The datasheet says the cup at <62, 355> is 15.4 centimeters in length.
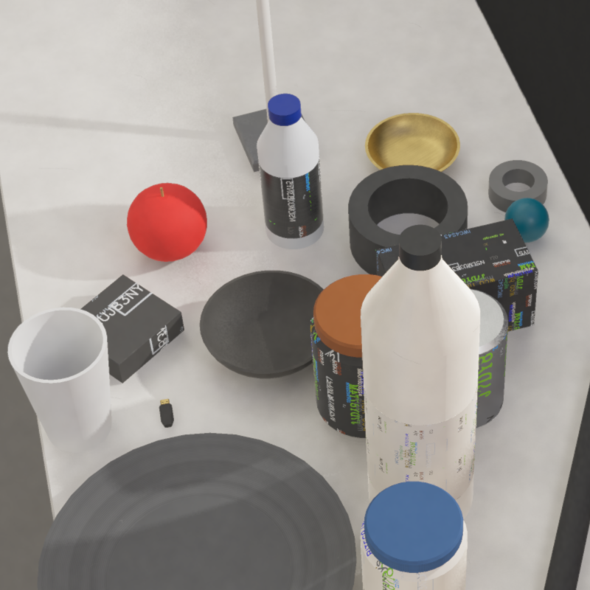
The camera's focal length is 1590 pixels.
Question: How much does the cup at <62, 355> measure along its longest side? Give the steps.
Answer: Physical size = 15.4 cm (from the question)
So the length is 15.4 cm.
